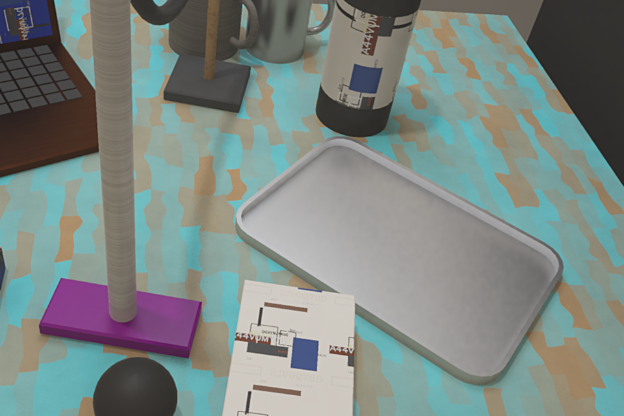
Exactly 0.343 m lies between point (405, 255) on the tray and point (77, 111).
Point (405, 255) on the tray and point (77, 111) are 0.343 m apart.
